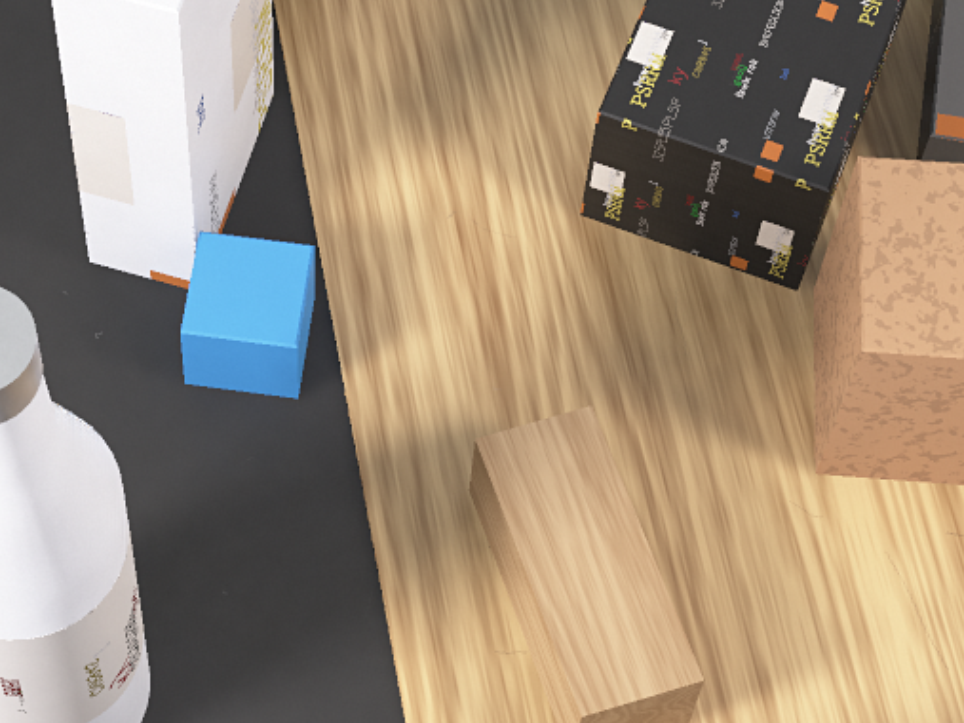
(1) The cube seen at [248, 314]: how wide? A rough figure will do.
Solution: about 4 cm
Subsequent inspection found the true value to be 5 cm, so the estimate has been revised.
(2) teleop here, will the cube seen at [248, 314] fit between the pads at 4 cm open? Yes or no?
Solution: no
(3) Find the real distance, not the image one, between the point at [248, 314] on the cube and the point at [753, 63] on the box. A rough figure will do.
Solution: about 23 cm
